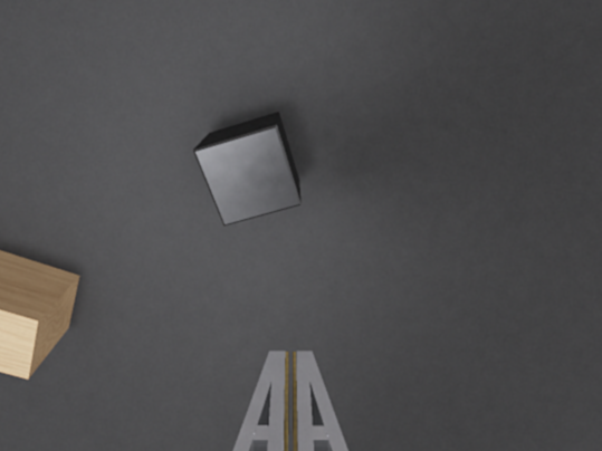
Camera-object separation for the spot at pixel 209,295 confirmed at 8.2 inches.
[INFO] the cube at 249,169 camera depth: 5.7 inches
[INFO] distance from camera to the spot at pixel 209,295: 8.2 inches
